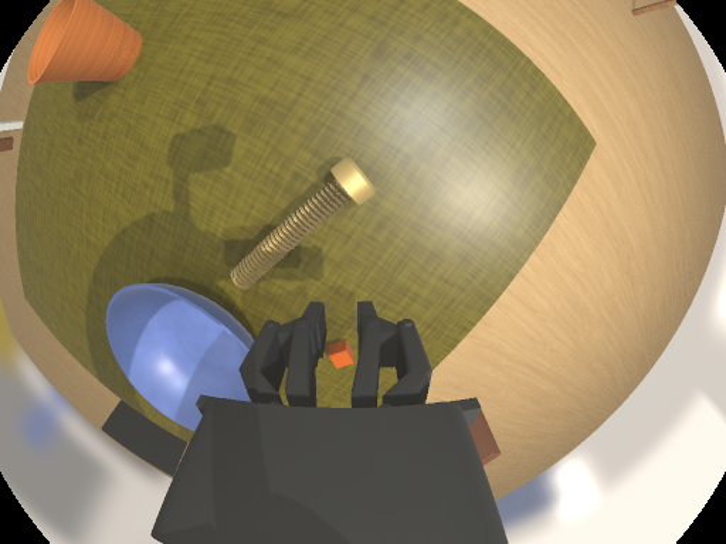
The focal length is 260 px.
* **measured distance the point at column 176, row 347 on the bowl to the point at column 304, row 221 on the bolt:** 21.3 cm
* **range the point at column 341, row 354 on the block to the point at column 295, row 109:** 19.8 cm
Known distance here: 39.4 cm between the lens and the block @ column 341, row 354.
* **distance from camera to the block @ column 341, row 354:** 39.4 cm
